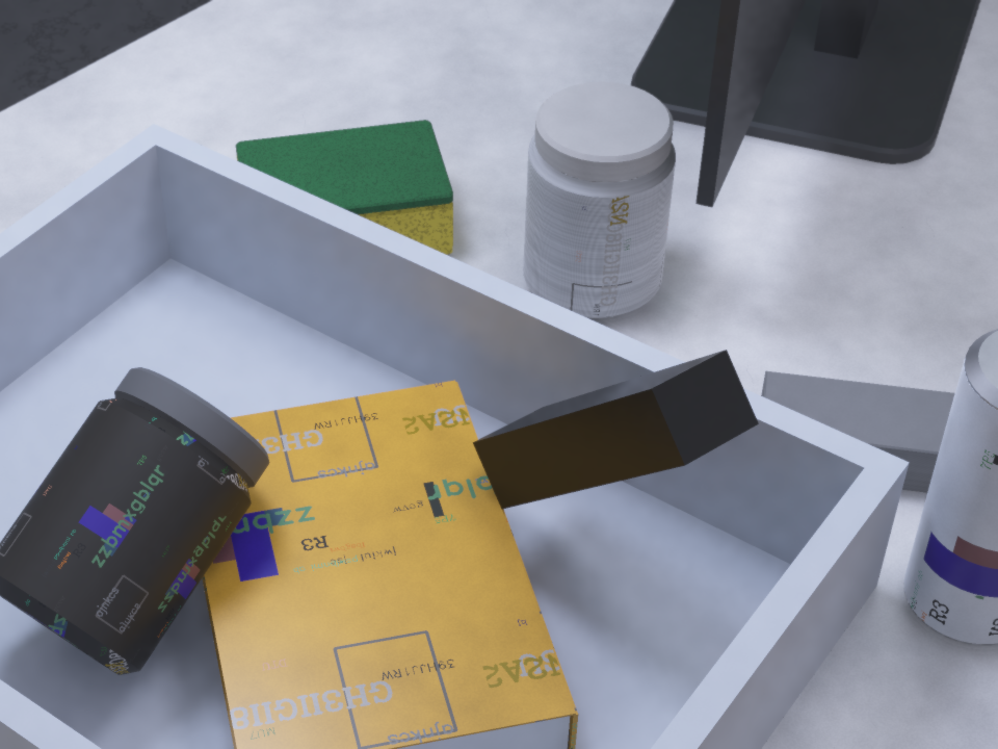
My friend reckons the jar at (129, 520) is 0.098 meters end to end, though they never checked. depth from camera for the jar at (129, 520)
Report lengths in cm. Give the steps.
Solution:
True span ≈ 10.5 cm
Edges: (53, 631), (206, 401)
Apparent span = √((206 − 53)² + (631 − 401)²) = 276 px
Focal length ≈ 1780 px
Distance from the camera = focal length × true span / apparent span = 1780 × 10.5 / 276 = 67.7 cm
